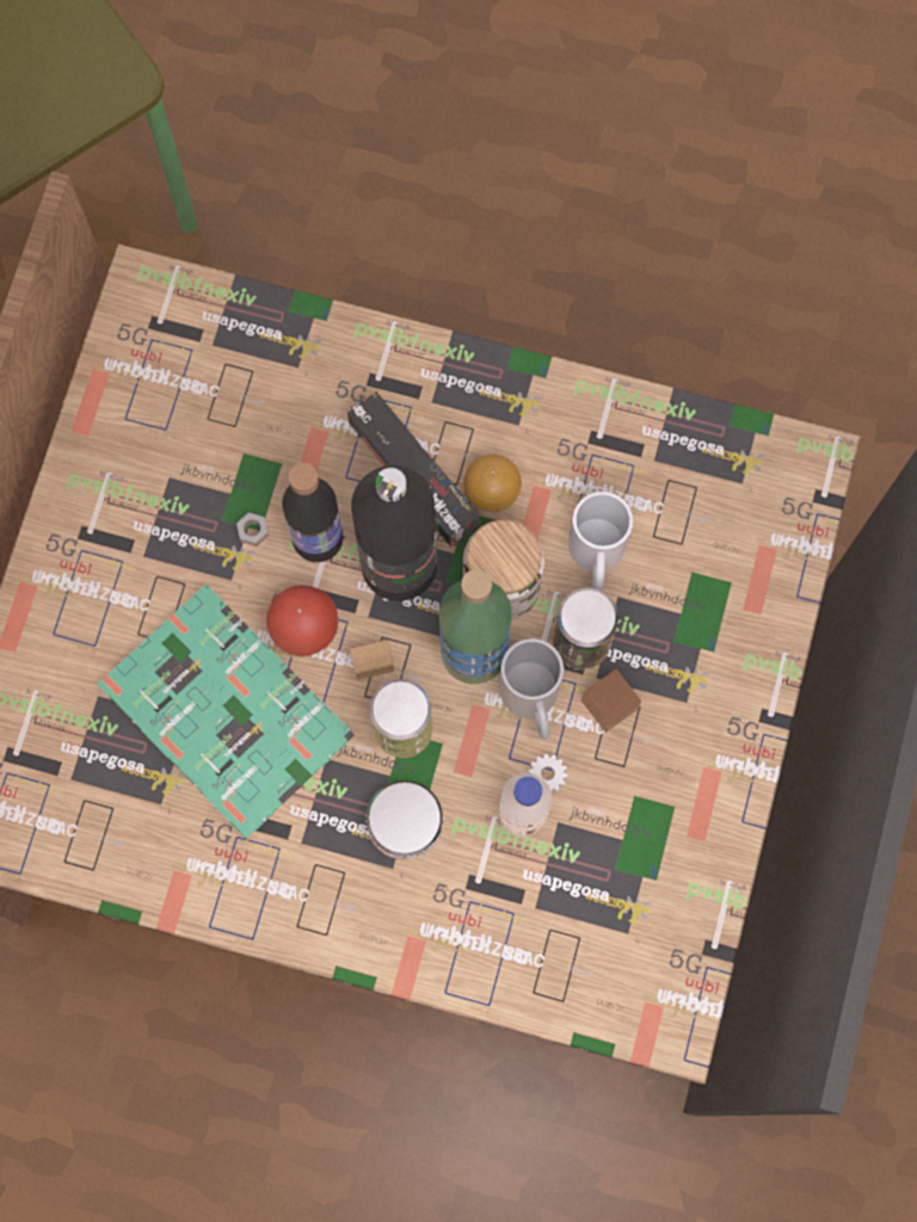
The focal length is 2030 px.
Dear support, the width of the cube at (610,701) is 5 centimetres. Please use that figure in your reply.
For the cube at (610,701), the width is 5 centimetres.
